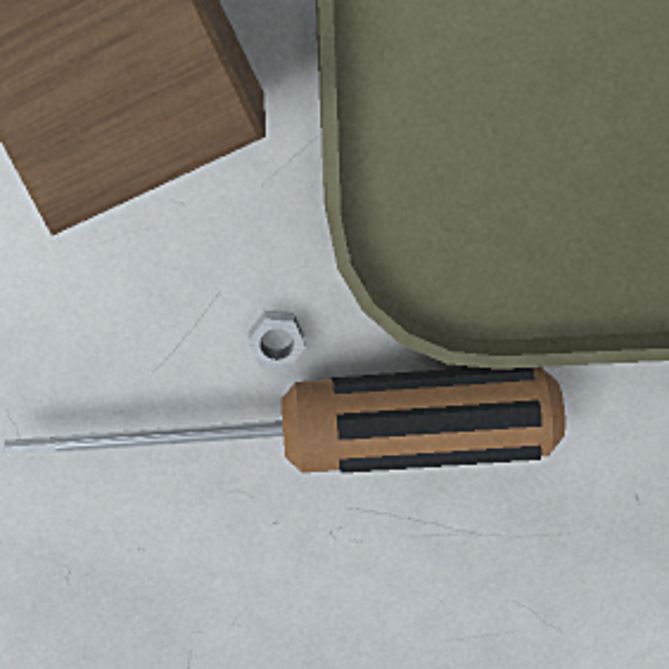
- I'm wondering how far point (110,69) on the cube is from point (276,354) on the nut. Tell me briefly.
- That's roughly 75 millimetres.
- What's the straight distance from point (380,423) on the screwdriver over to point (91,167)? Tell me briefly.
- Estimated: 75 millimetres.
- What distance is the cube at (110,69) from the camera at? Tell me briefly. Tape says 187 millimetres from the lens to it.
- I'll go with the given 187 millimetres.
